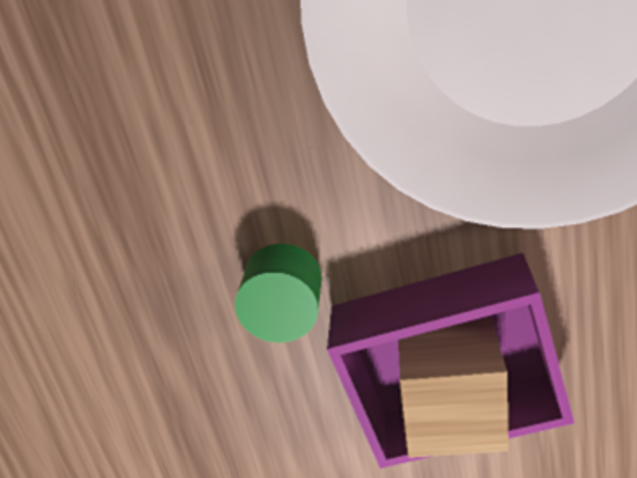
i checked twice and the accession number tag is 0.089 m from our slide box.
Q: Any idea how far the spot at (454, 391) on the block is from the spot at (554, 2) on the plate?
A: Straight line: 0.182 m.
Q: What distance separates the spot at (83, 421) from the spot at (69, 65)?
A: About 0.218 m.
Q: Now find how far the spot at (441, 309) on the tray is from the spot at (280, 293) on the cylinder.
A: The distance is about 0.078 m.
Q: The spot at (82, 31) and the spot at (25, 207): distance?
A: I'd say 0.099 m.
